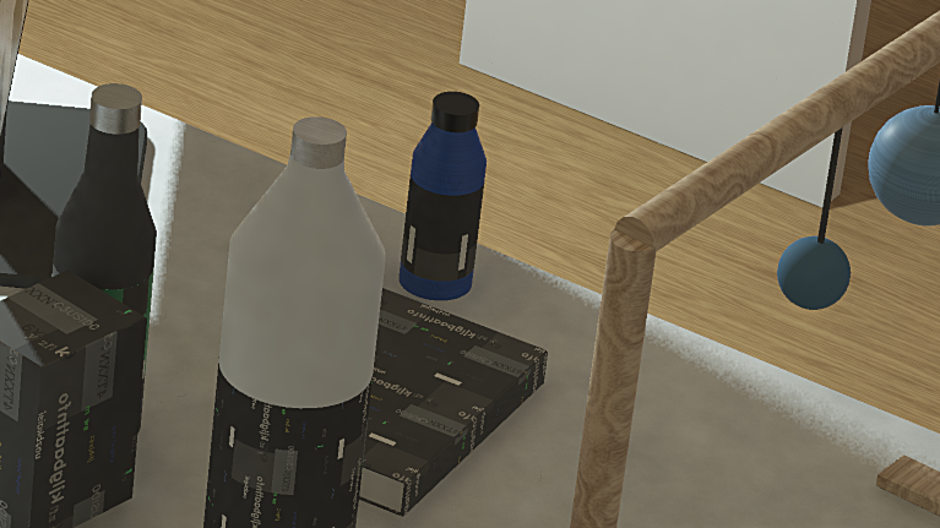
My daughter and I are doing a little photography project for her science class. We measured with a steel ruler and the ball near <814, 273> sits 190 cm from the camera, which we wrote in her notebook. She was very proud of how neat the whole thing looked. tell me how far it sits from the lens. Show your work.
Depth = 190.0 cm, as given
So the depth is 190.0 cm.
